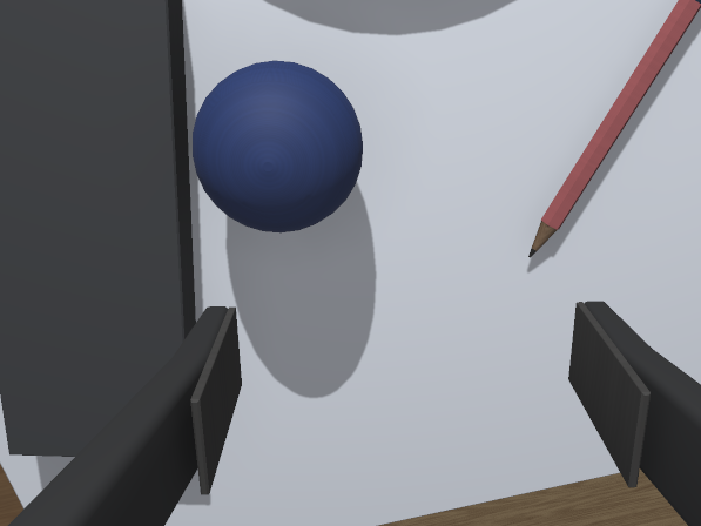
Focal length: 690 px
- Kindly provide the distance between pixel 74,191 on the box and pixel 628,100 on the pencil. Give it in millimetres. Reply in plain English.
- 236 mm
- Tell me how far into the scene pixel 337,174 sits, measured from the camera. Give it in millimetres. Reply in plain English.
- It's roughly 253 mm from the lens.
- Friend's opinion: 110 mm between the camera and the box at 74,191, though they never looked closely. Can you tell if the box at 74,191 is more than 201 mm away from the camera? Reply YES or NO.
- YES
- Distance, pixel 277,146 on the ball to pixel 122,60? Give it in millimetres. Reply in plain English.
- Close to 81 mm.
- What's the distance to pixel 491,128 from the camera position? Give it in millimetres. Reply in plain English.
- I'd say 302 mm.
